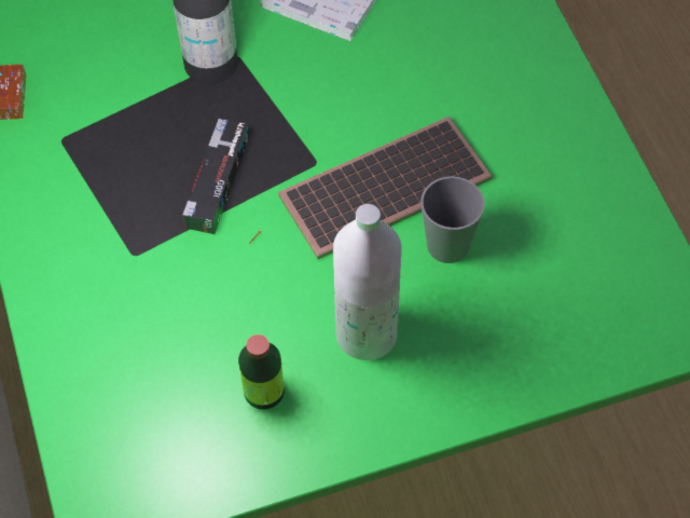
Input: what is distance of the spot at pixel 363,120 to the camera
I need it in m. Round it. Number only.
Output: 2.1
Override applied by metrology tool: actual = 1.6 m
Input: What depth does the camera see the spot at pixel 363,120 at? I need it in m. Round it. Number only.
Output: 1.6
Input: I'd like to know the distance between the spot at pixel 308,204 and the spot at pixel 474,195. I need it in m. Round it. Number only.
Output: 0.2
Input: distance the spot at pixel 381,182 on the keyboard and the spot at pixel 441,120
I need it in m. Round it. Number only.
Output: 0.1
